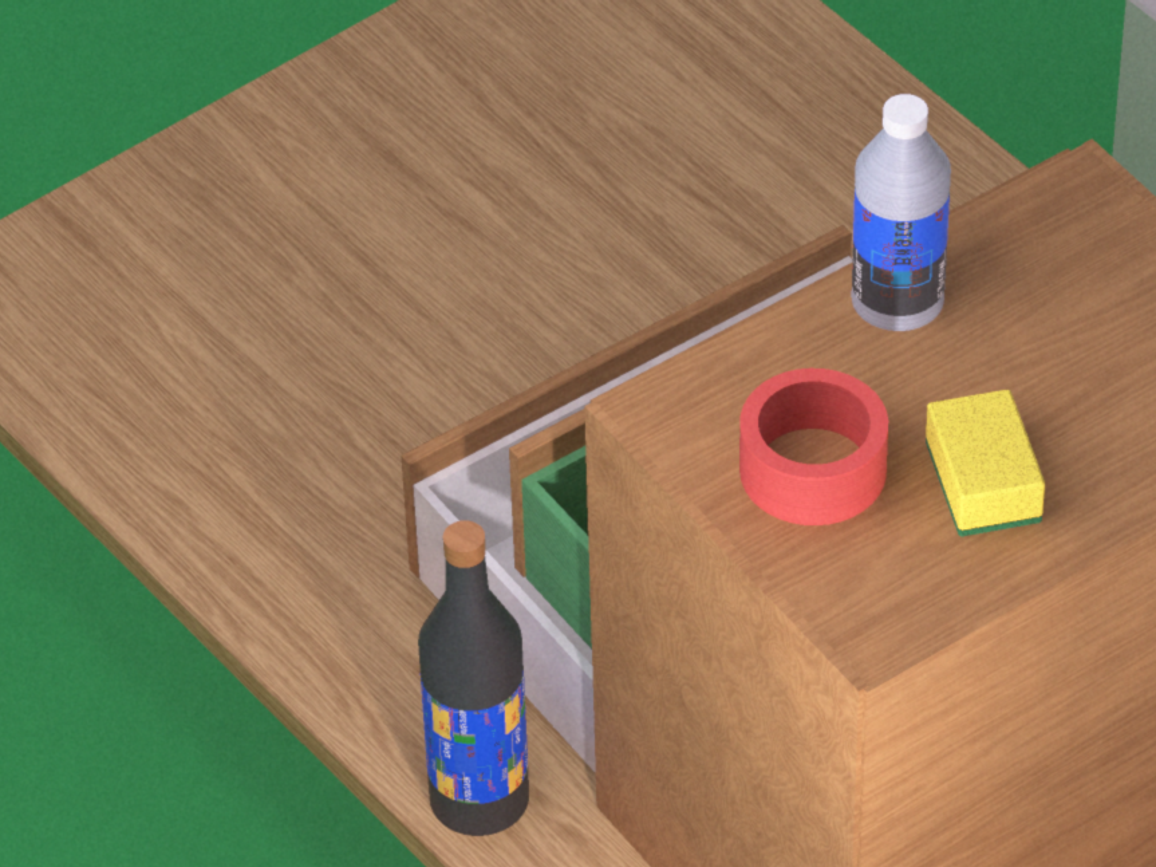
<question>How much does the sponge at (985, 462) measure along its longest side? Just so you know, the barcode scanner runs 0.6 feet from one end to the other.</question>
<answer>0.3 feet.</answer>
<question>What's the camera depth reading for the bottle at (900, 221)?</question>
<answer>10.9 feet.</answer>
